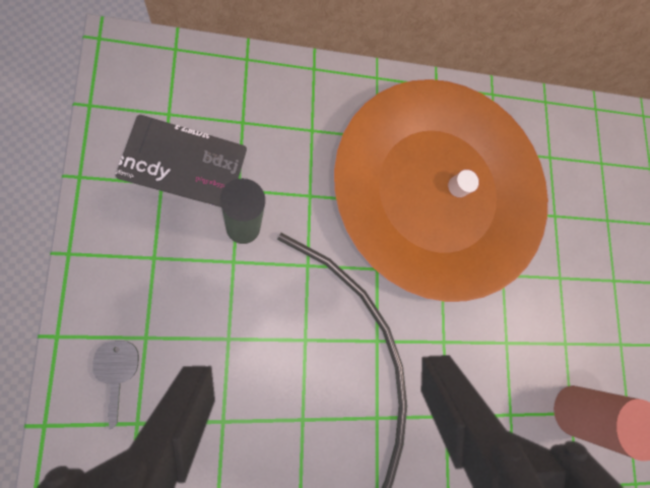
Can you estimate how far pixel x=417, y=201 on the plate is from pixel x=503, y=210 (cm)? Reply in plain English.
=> I get 7.8 cm.
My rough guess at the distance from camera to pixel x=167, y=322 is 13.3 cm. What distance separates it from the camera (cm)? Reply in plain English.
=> It's roughly 28.8 cm from the lens.
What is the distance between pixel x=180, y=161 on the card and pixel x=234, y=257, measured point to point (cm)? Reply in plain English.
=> Straight line: 8.5 cm.
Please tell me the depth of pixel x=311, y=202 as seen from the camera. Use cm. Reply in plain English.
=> Its depth is about 32.5 cm.
